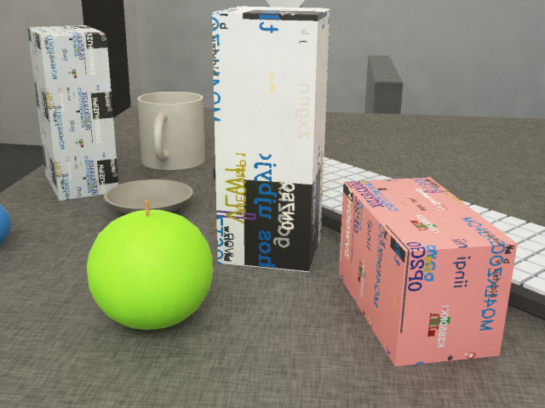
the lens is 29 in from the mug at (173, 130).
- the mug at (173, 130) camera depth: 29 in
